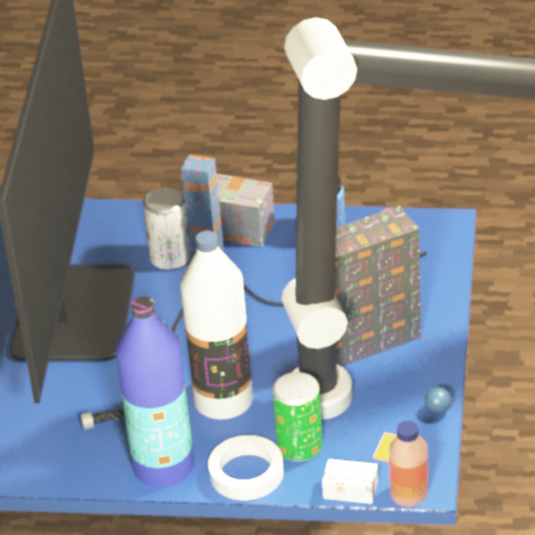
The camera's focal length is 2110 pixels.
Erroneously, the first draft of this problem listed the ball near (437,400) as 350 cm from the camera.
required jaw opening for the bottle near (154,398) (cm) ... 9
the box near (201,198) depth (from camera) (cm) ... 331
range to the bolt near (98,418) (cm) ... 310
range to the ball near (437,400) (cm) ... 311
